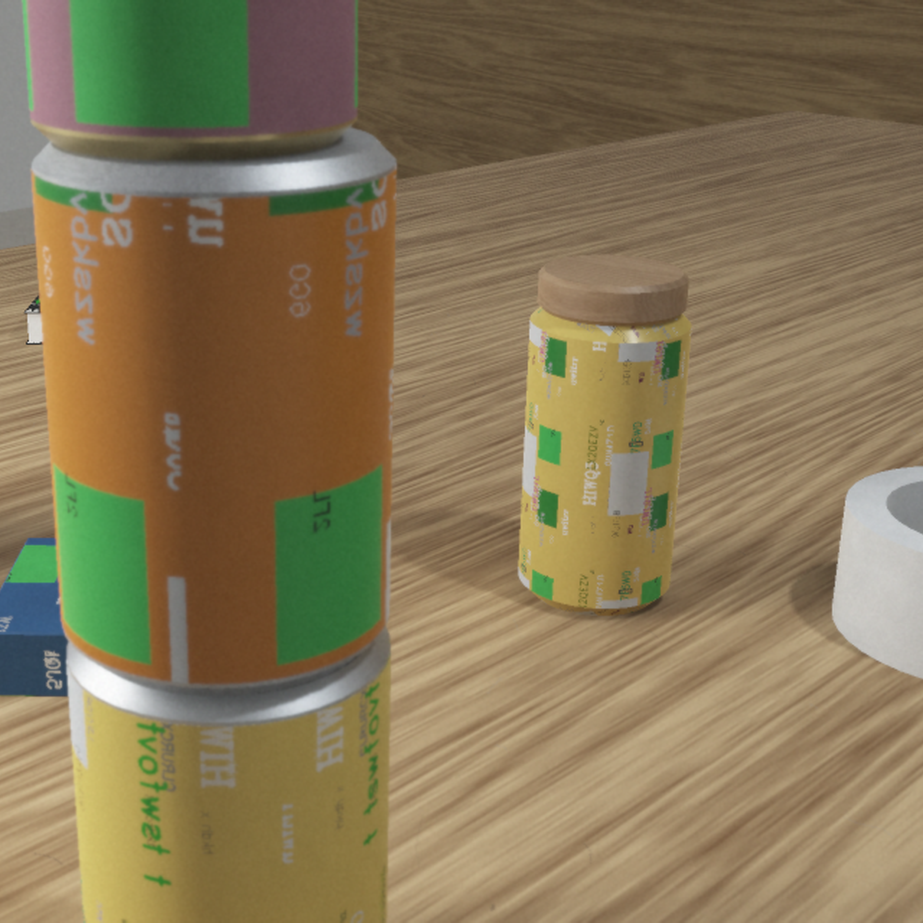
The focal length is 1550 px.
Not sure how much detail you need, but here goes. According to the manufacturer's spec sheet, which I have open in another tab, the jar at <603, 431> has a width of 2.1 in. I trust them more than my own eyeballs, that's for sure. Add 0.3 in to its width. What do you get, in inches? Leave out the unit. 2.4
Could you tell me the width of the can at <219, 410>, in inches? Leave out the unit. 2.5
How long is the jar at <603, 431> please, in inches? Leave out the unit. 5
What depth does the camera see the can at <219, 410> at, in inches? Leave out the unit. 10.6
